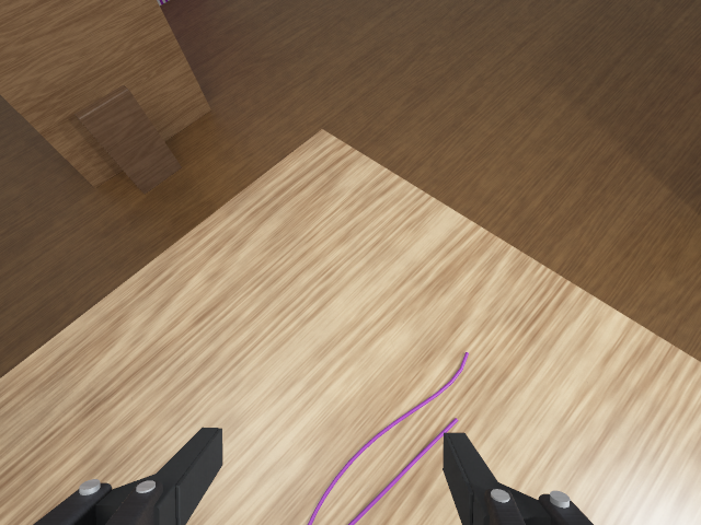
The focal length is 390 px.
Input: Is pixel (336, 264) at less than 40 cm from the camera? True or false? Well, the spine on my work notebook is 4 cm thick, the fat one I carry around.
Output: False
